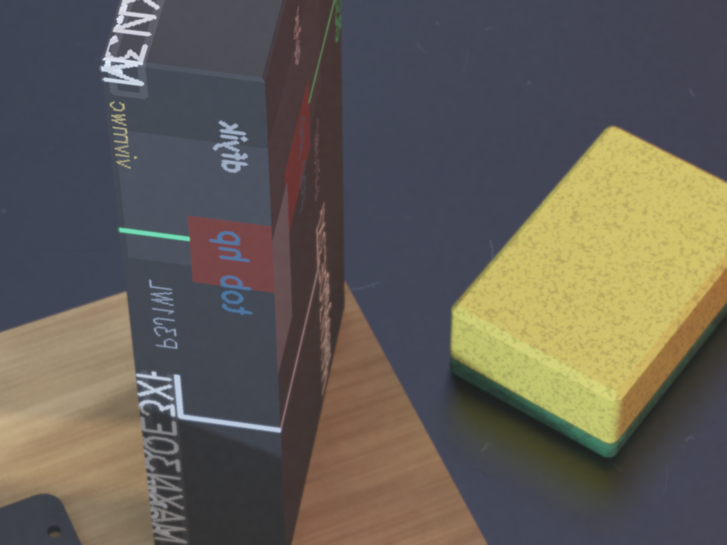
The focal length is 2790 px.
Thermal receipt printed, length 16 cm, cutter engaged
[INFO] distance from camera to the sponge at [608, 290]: 79.5 cm
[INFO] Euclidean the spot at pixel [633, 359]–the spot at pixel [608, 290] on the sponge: 2.5 cm
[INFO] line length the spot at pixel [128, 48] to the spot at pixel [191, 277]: 7.5 cm
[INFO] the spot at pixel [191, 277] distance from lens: 67.7 cm
